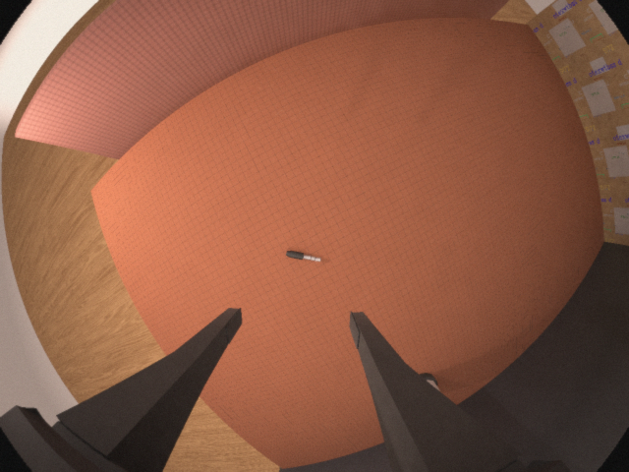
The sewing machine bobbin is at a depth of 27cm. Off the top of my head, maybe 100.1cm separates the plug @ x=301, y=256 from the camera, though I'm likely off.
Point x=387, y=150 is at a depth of 36.7cm.
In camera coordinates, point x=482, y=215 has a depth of 38.2cm.
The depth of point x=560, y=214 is 38.6cm.
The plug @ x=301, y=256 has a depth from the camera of 37.1cm.
